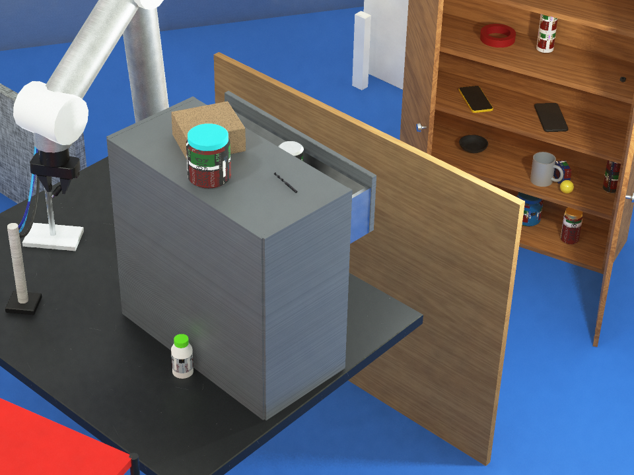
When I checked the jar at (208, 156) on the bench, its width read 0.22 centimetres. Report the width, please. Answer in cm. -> 0.22 centimetres can't be right. It looks like about 8 centimetres.
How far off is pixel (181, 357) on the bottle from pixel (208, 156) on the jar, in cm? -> about 49 centimetres
